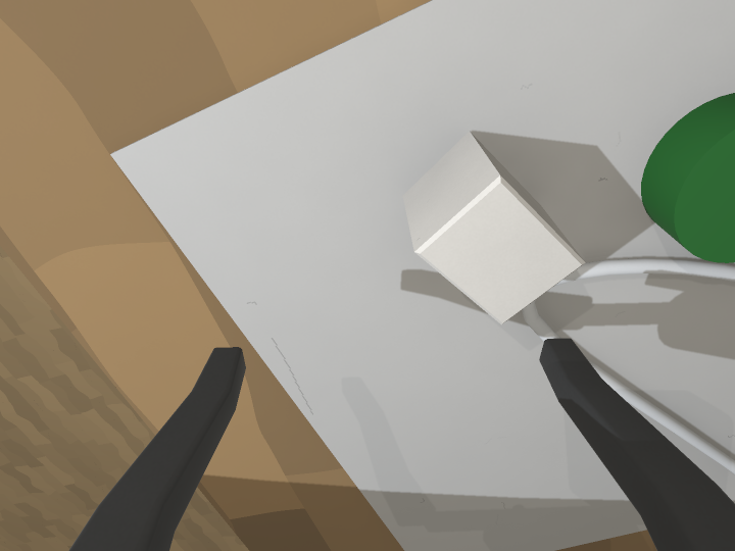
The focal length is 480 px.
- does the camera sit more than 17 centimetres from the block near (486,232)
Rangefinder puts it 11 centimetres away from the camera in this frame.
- no
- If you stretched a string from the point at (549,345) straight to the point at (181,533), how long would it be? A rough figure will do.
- It comes to 167 centimetres.
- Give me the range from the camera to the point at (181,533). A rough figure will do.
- It's 146 centimetres away.
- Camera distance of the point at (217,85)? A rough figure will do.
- The camera is 13 centimetres from the point at (217,85).
